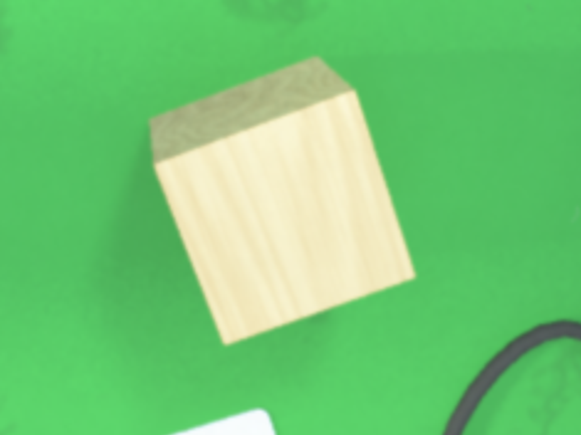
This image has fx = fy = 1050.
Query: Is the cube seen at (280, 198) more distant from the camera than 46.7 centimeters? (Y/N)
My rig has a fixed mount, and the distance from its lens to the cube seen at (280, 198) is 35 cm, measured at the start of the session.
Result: N
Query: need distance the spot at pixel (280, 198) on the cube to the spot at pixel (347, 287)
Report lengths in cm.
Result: Straight line: 4 centimeters.
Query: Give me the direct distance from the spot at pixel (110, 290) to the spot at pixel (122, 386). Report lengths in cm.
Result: I get 4.4 centimeters.
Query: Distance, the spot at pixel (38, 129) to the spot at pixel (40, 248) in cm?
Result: Straight line: 4.9 centimeters.
